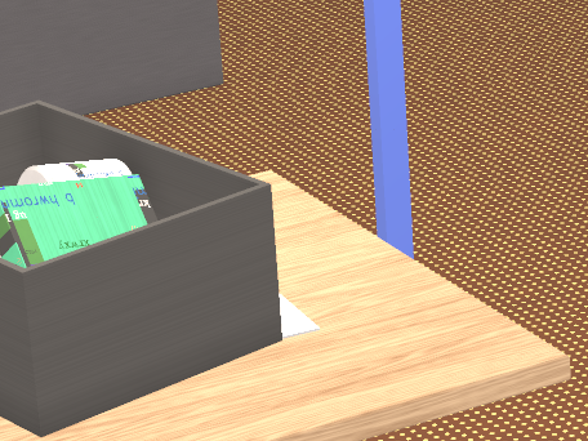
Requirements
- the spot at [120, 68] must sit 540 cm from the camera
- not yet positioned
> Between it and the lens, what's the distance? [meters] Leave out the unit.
5.92
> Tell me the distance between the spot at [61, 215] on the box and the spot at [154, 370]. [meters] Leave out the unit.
0.18
